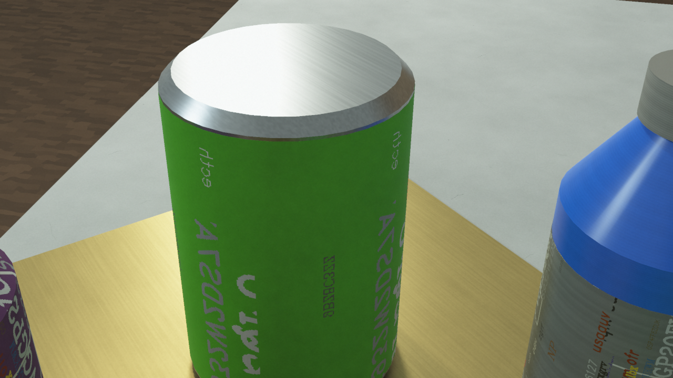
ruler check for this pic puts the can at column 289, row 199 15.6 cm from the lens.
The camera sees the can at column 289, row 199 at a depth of 15.6 cm.
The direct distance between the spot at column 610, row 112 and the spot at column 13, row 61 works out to 167.1 cm.
